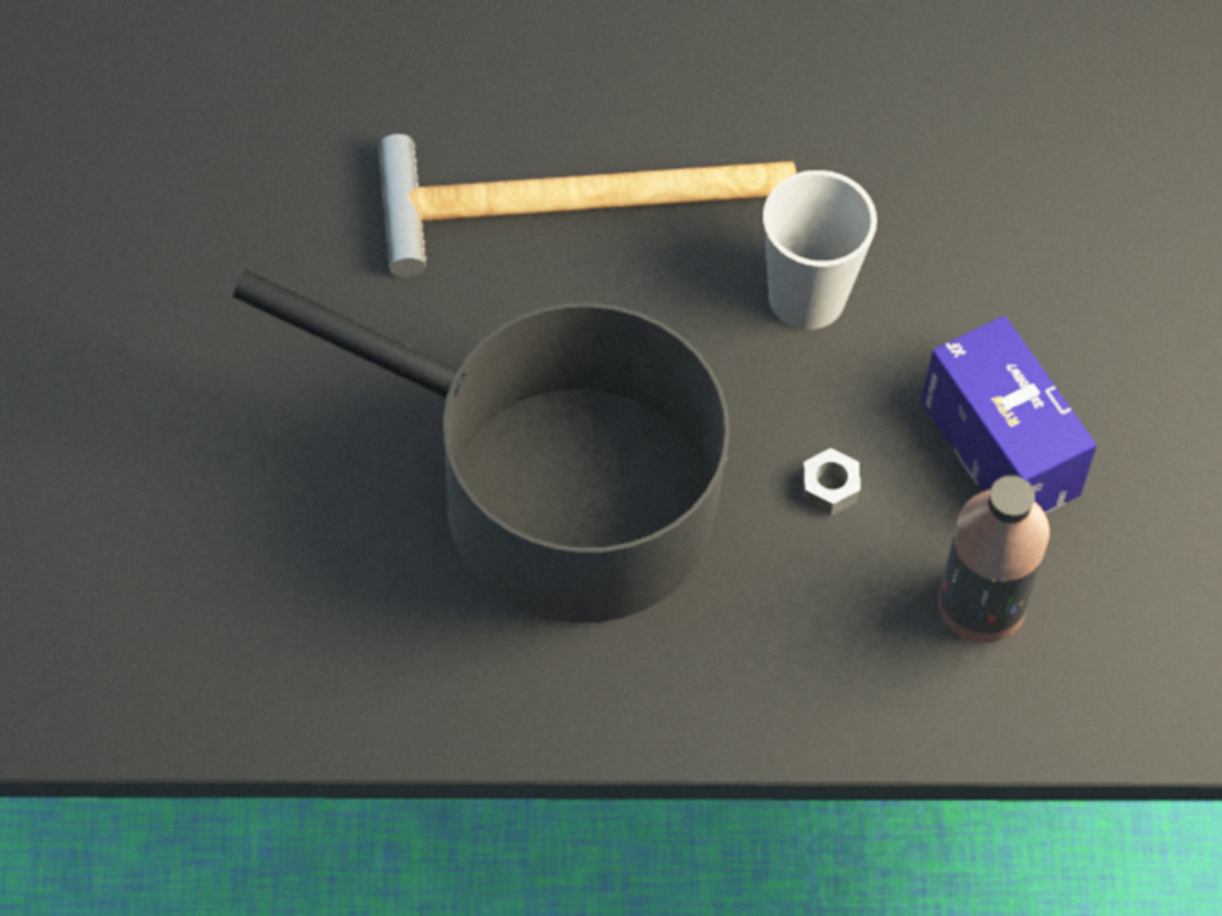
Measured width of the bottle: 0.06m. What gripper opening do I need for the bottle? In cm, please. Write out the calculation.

Physical span ≈ 6.0 cm, as given
Answer: 6.0 cm
